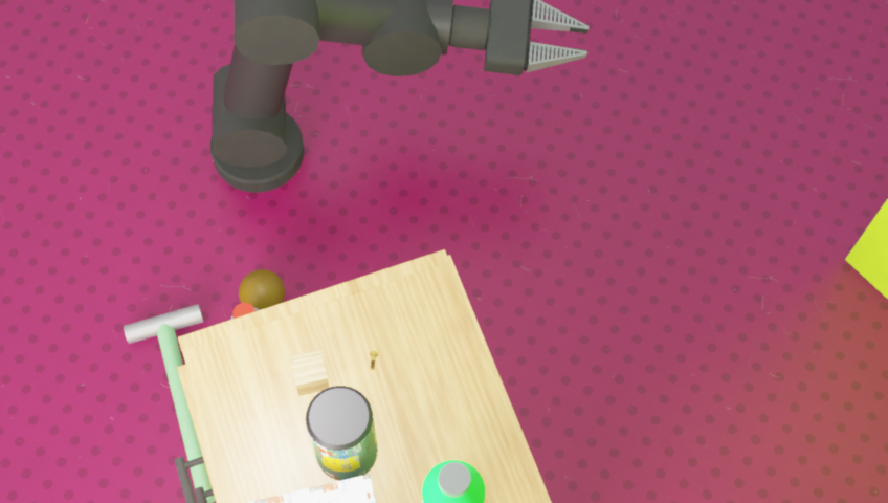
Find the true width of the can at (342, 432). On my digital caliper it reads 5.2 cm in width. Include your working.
True size = 5.2 cm (from the question)
So the width is 5.2 cm.
